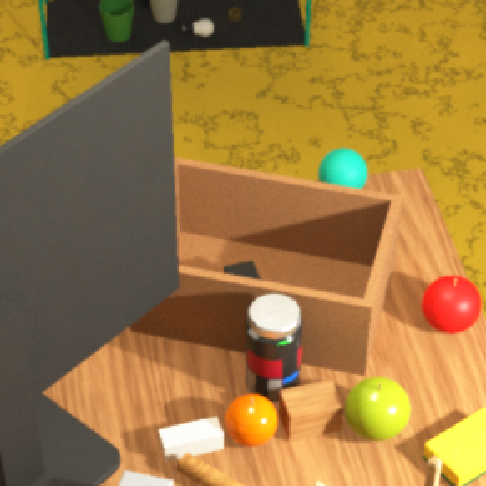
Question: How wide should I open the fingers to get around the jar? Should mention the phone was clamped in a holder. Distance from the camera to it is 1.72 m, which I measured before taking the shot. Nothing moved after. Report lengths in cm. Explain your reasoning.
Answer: Distance from the camera ≈ 172.0 cm, as given
Endpoints: (246, 348), (301, 348)
Apparent span = 301 - 246 = 55 px
Focal length ≈ 1480 px
Actual span = distance from the camera * apparent span / focal length = 172.0 * 55 / 1480 = 6.4 cm
